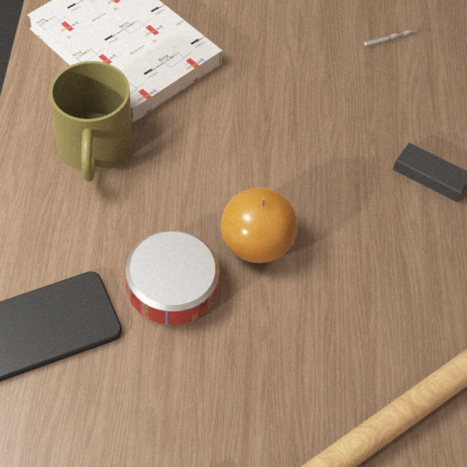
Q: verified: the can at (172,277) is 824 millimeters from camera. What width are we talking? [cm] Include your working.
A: Distance from the camera = 82.4 cm (from the question)
Opposite edges: (126, 277), (218, 277)
Size in the image = 218 - 126 = 92 px
Focal length ≈ 920 px
Actual size = distance from the camera · size in the image / focal length = 82.4 · 92 / 920 = 8.2 cm
